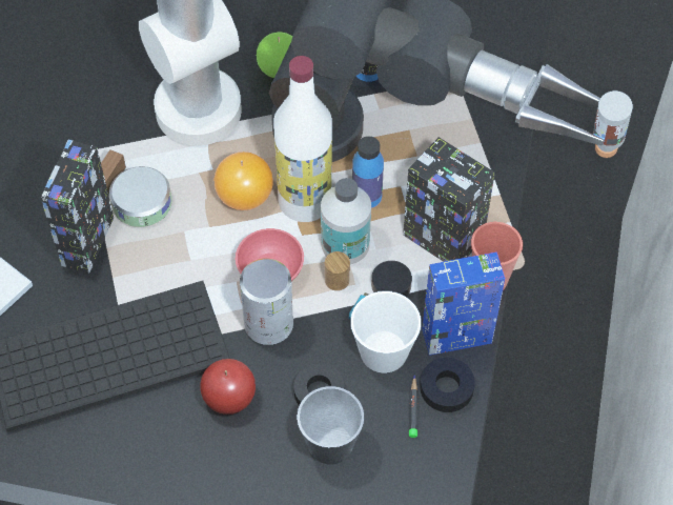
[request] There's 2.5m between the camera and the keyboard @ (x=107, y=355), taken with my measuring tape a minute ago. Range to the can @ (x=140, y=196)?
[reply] 2.64m
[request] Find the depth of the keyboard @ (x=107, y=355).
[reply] 2.5m
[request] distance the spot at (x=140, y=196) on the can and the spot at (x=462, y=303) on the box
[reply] 0.65m
